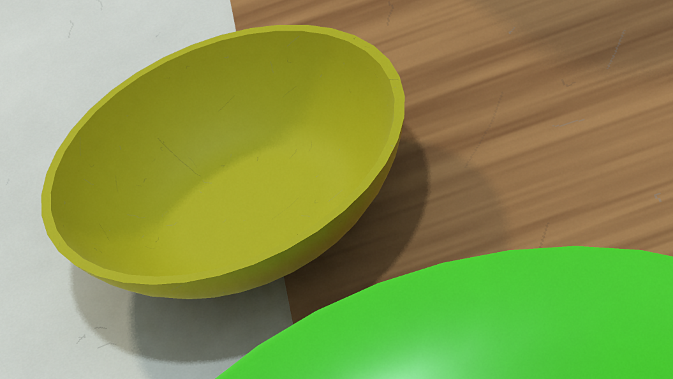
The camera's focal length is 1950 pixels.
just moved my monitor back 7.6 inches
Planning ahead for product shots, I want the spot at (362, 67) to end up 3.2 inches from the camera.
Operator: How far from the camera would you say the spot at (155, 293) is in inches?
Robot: 20.9 inches
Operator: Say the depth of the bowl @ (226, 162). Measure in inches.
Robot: 23.4 inches
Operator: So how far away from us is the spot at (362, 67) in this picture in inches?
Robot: 22.6 inches
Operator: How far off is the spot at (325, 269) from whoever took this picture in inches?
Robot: 21.7 inches
